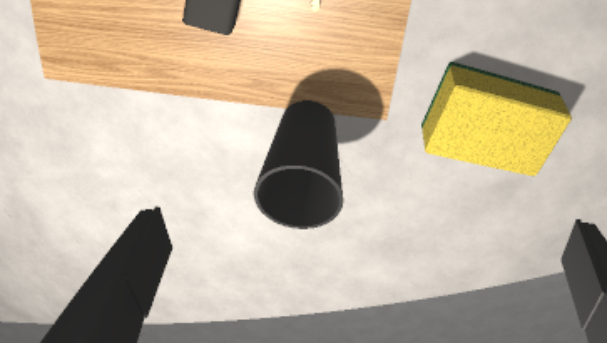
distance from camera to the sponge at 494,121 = 408 millimetres
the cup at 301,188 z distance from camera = 451 millimetres
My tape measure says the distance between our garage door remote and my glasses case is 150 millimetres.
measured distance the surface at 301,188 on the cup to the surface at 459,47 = 178 millimetres
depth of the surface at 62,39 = 439 millimetres
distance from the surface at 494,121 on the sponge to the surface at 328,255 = 270 millimetres
